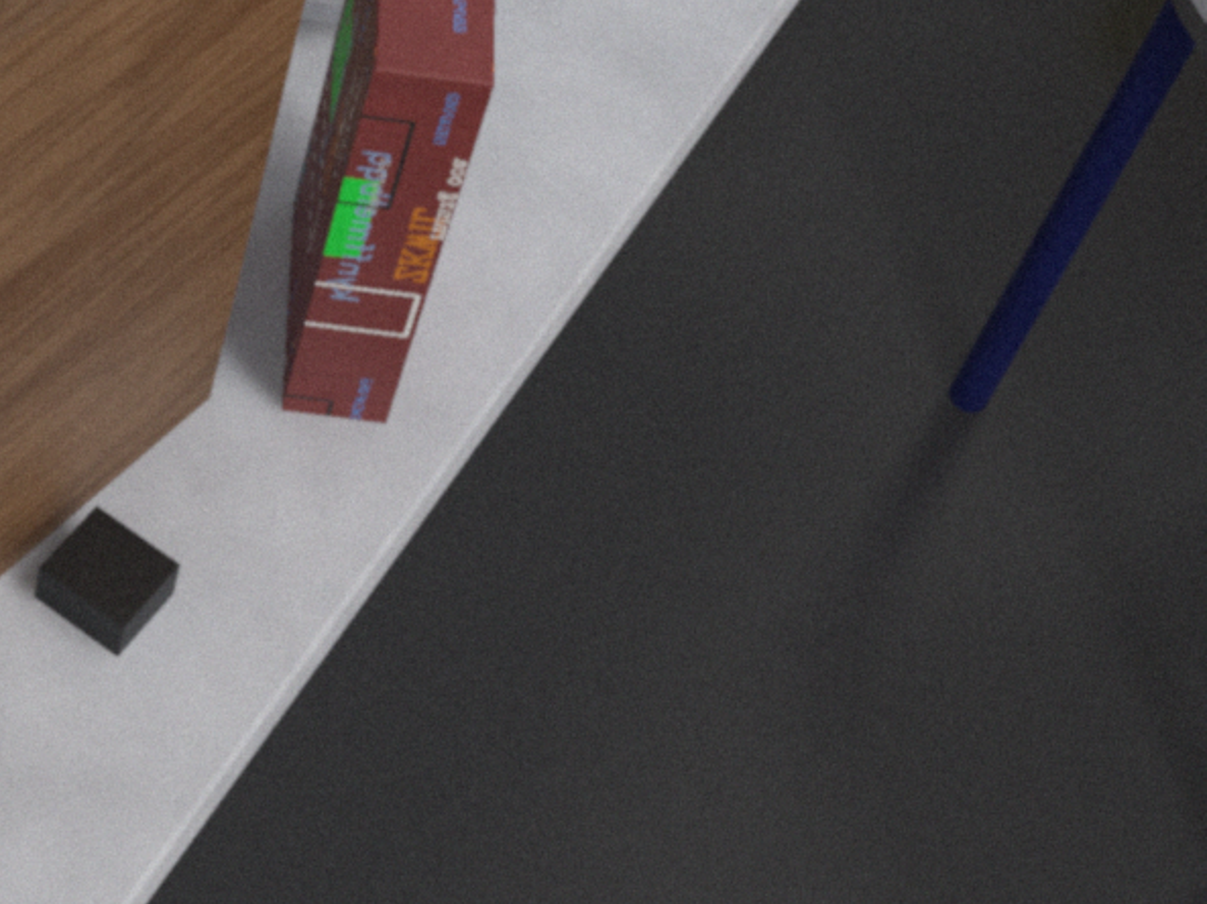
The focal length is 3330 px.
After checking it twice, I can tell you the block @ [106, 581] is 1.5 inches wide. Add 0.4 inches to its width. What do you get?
1.9 inches.

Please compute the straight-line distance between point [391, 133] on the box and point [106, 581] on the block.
7 inches.

